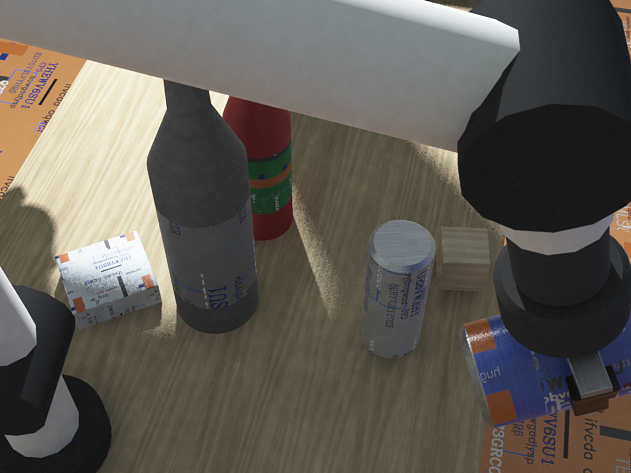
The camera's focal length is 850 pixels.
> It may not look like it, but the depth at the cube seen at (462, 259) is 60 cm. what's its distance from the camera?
60 cm.
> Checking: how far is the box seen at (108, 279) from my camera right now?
Roughly 60 cm.
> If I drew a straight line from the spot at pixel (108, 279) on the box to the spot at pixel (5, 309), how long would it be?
Roughly 19 cm.
